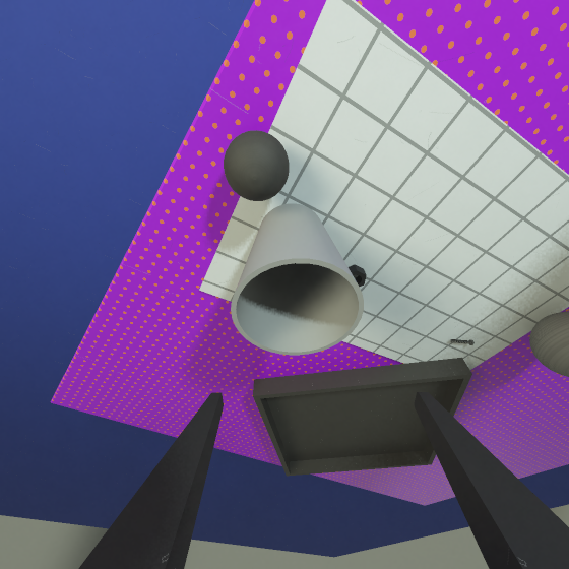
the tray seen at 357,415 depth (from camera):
43.4 centimeters
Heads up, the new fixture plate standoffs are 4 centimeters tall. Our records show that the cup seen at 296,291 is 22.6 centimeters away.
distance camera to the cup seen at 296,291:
22.6 centimeters
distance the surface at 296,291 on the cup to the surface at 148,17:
74.6 centimeters
